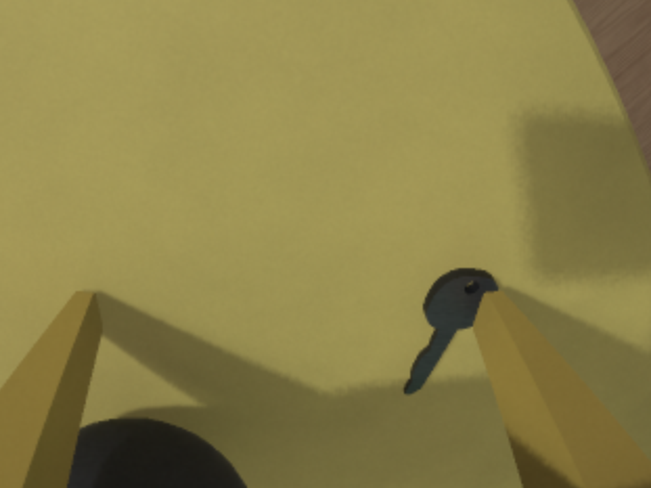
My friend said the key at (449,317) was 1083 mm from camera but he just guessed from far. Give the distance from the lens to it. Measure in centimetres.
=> 13.7
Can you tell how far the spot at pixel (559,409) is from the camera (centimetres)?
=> 9.8
